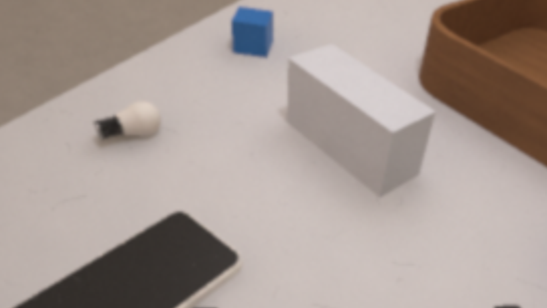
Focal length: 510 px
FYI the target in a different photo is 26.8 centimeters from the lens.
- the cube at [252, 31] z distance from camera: 54.2 centimeters
